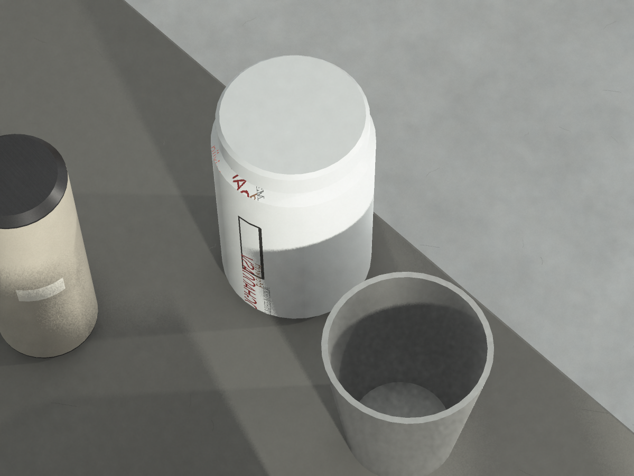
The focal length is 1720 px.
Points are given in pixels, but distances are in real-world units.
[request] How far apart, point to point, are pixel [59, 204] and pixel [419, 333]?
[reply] approx. 19 cm
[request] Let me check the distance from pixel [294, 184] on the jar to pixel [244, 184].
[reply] approx. 2.8 cm
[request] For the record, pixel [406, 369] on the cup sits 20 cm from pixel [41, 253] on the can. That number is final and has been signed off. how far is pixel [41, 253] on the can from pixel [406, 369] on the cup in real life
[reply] 20 cm
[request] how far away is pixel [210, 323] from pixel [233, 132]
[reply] approx. 13.9 cm
